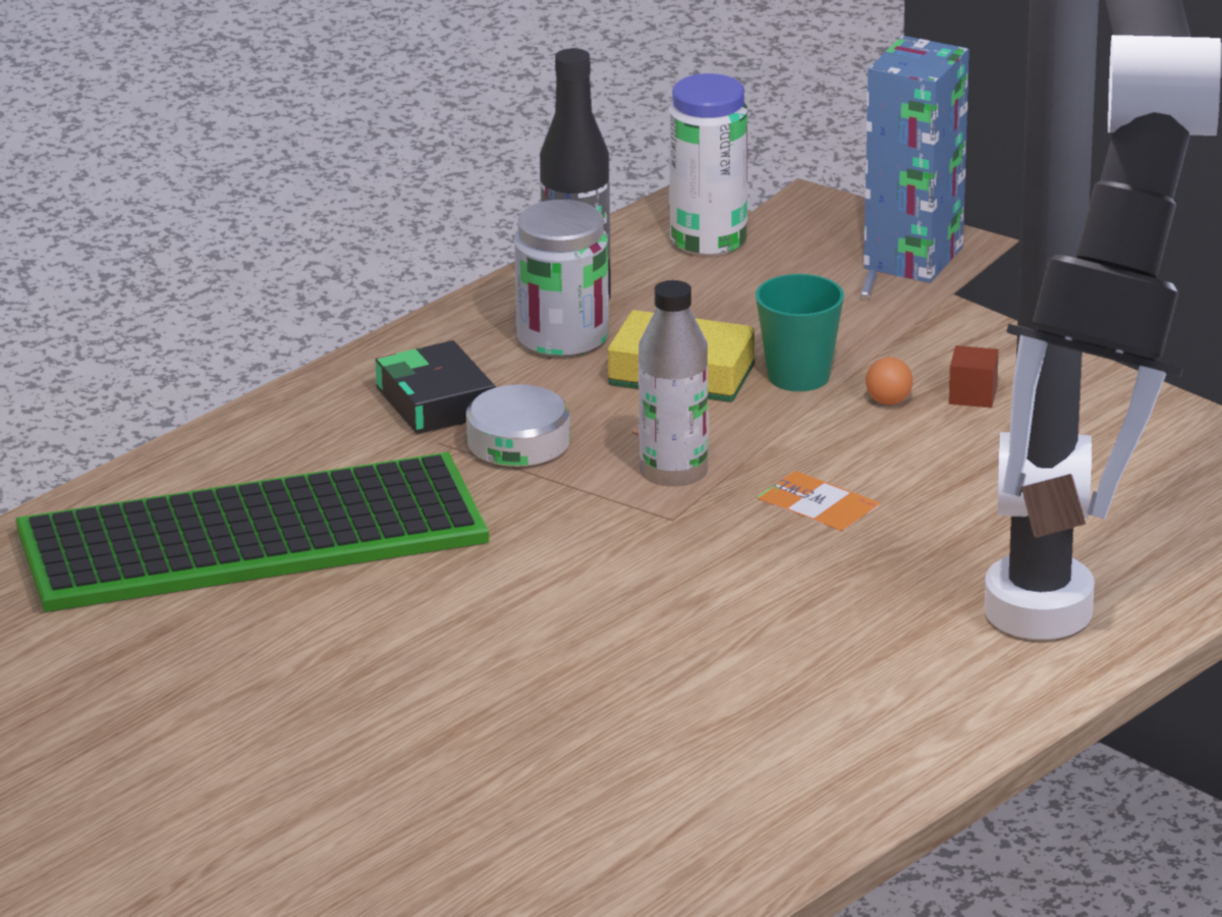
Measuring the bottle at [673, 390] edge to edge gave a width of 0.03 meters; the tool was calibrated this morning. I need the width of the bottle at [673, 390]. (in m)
0.03 meters
